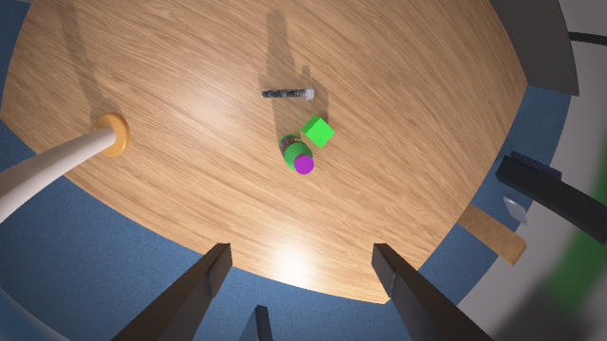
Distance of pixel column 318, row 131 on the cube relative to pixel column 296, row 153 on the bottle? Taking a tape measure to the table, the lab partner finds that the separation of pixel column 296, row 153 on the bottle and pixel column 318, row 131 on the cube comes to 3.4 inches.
3.4 inches
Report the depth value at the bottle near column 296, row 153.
14.4 inches
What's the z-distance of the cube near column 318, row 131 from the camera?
16.8 inches
